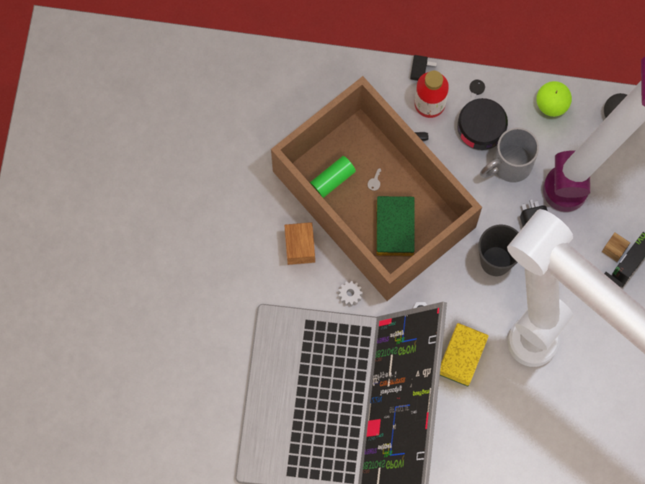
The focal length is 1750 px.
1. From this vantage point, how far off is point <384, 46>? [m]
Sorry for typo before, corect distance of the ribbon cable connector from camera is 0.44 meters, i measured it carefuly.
3.93 meters.
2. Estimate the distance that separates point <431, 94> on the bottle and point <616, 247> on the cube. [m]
0.4 meters.
